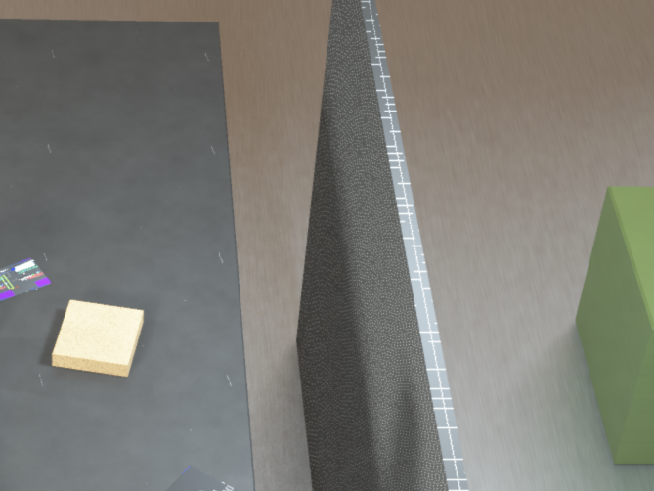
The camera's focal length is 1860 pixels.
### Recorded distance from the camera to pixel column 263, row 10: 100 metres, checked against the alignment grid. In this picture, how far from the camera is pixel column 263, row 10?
I think there's been a mix-up: it looks like 3.98 metres, not 100 metres.

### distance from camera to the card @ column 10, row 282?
2.28 metres

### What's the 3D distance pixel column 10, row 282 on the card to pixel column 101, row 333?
0.16 metres

